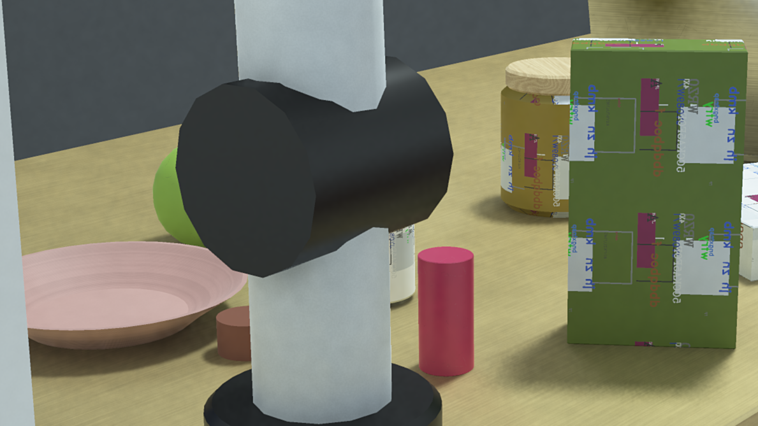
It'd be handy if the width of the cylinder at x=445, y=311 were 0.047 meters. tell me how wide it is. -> 0.03 meters.
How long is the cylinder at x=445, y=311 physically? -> 0.071 meters.
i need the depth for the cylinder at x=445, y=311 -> 0.85 meters.
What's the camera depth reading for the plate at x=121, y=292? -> 0.991 meters.
